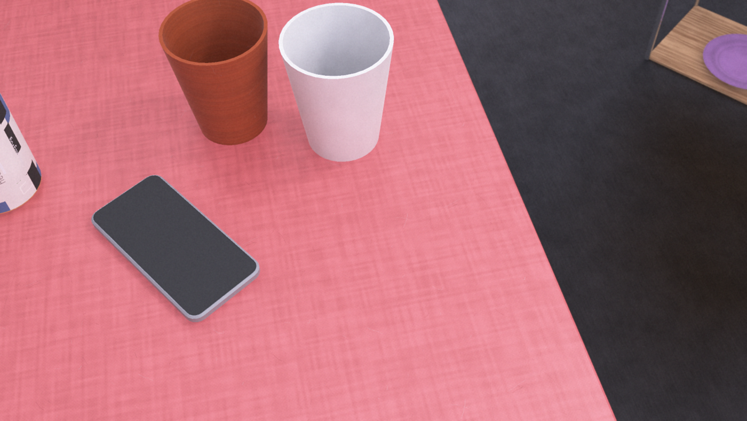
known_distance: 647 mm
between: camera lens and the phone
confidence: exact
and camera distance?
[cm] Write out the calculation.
Distance from the camera = 64.7 cm (given)
Answer: 64.7 cm
